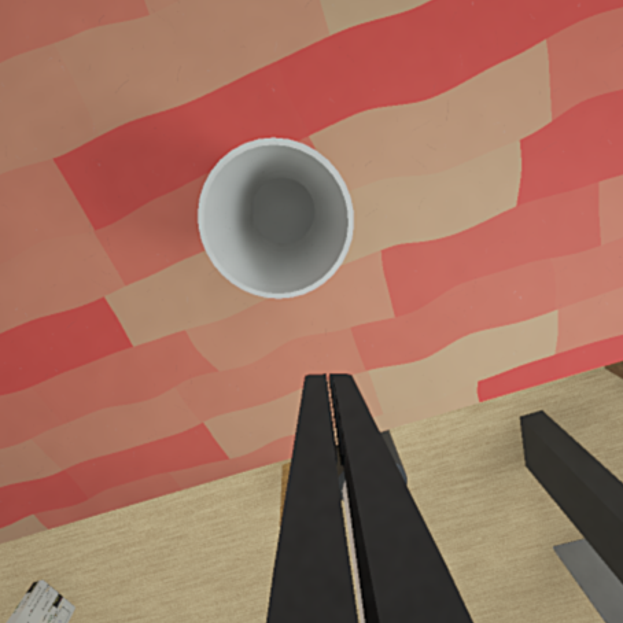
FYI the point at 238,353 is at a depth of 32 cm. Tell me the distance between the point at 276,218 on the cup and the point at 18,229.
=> 23 cm
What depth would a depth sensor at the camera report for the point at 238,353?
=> 32 cm
